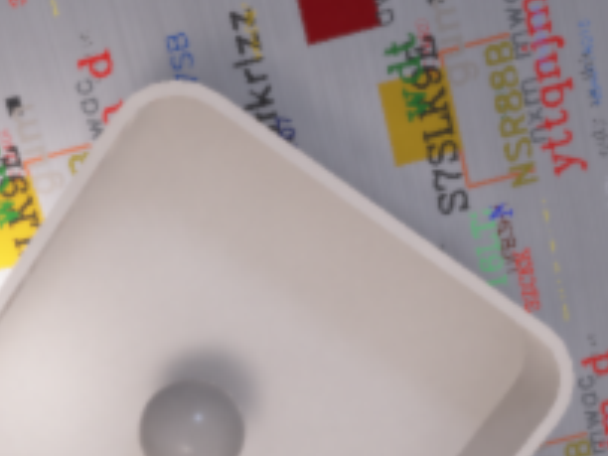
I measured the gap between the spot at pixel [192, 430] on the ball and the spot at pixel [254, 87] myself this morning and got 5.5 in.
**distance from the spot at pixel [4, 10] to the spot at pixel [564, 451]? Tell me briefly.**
11.9 in

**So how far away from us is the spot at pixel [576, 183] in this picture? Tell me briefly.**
The camera is 16.5 in from the spot at pixel [576, 183].

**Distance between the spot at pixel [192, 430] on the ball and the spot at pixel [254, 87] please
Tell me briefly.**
Using the given value, 5.5 in.

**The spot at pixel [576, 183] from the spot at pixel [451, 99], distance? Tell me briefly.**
It comes to 2.5 in.

